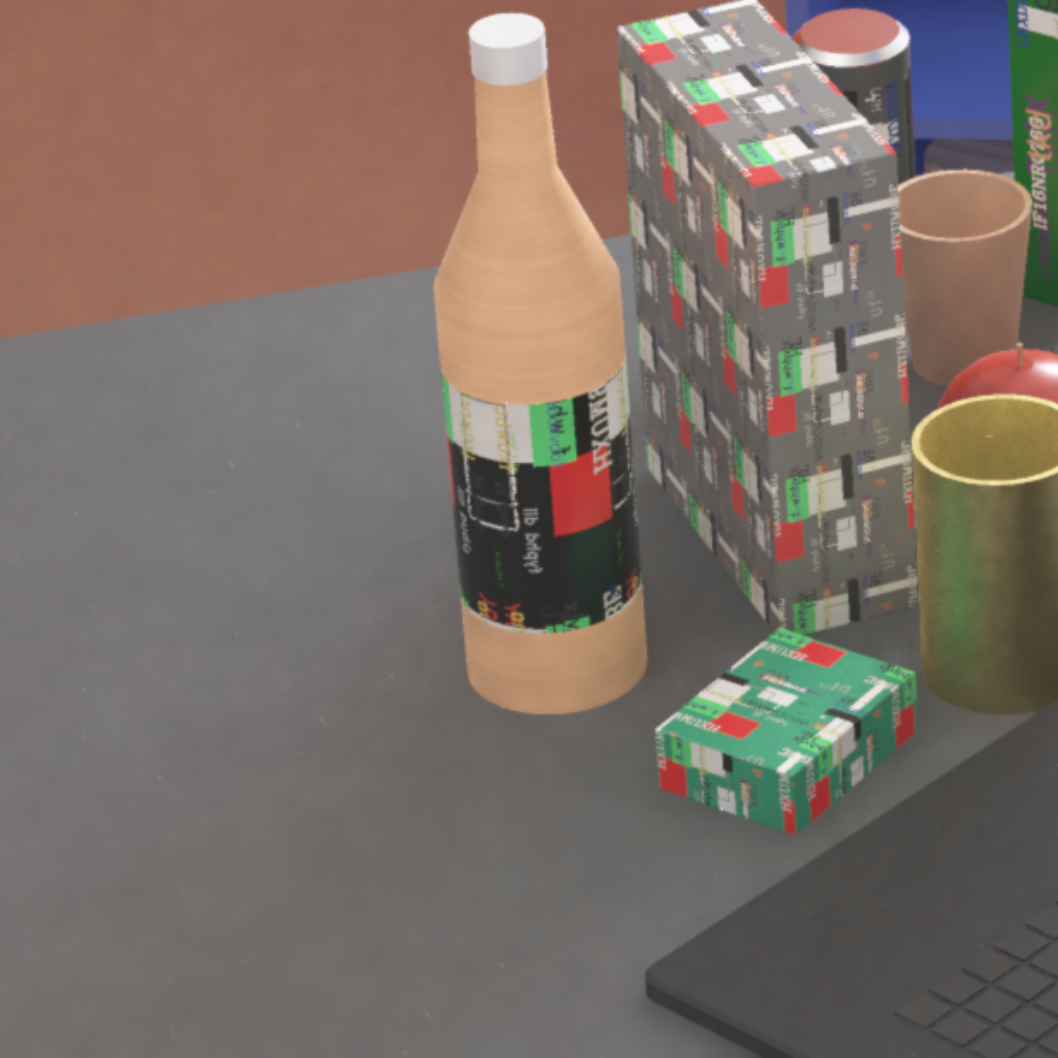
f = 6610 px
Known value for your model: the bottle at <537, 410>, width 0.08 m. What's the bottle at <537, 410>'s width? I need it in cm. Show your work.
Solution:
Real span ≈ 8.0 cm (your figure)
Answer: 8.0 cm
